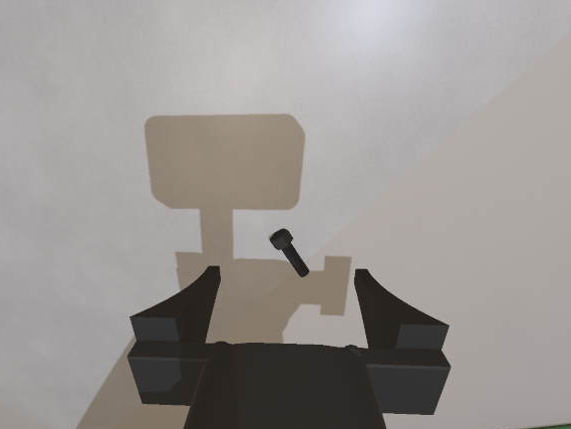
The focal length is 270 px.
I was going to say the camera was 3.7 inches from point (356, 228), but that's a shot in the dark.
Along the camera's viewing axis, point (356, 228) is 5.3 inches out.
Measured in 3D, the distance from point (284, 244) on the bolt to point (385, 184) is 2.1 inches.
